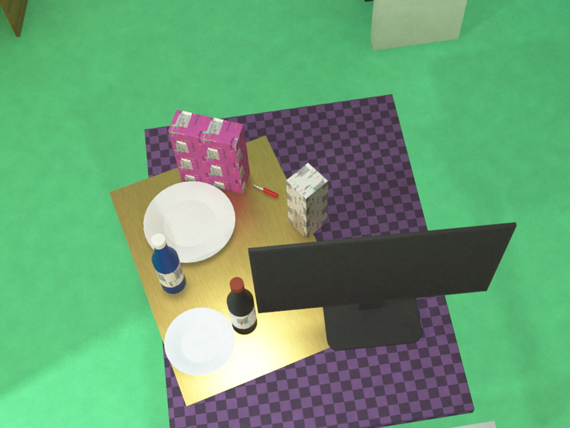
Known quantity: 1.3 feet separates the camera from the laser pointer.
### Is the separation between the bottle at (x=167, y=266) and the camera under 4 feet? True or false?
false

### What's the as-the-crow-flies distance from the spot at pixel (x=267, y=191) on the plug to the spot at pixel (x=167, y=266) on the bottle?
1.2 feet

